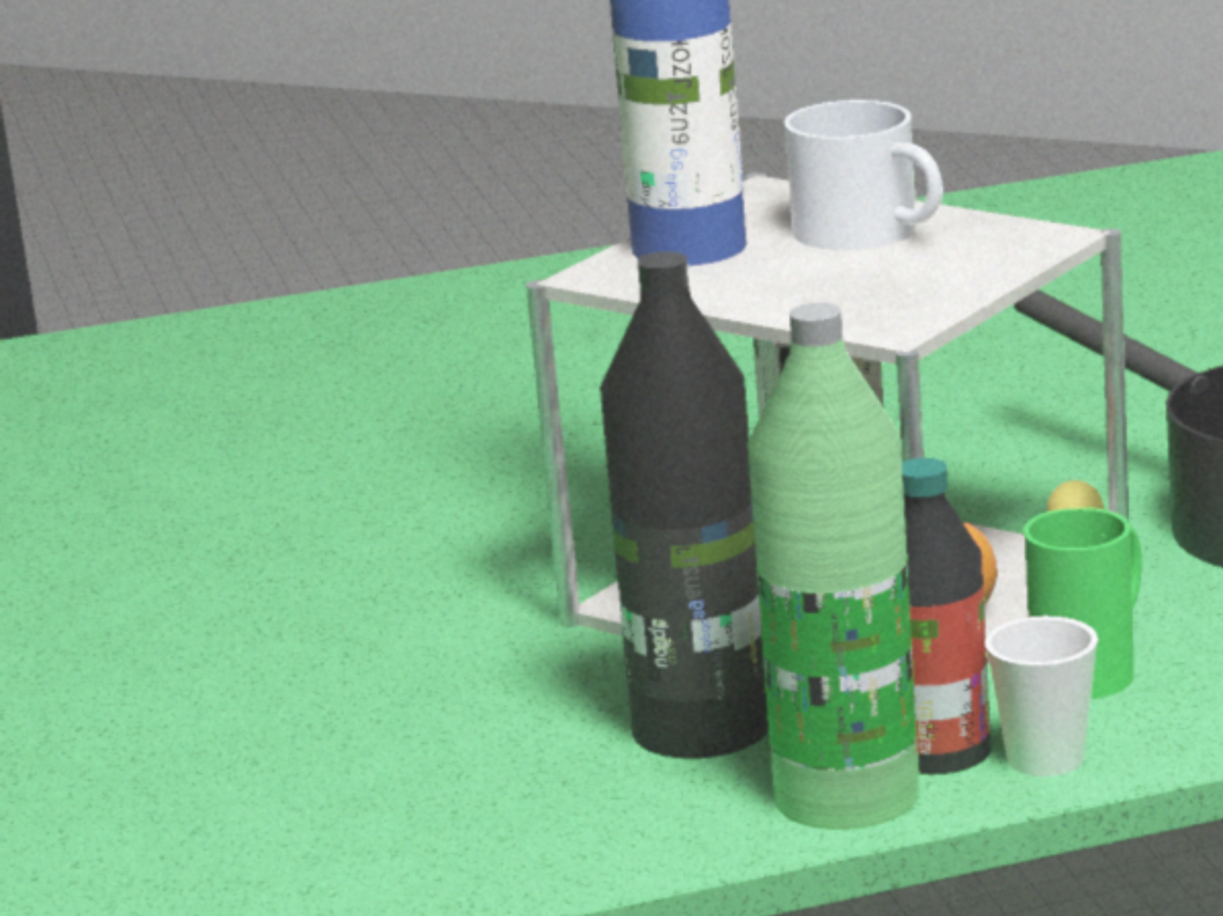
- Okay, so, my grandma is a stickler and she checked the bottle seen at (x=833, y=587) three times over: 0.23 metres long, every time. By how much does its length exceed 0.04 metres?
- That comes to 0.19 metres.
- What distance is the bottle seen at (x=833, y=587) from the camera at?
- The camera is 1.51 metres from the bottle seen at (x=833, y=587).
